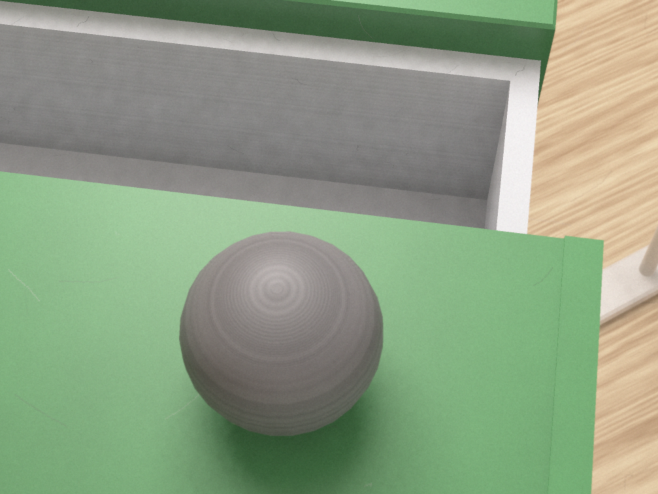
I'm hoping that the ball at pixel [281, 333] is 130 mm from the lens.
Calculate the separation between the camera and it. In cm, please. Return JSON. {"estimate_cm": 24.7}
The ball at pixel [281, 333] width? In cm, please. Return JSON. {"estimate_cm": 4.2}
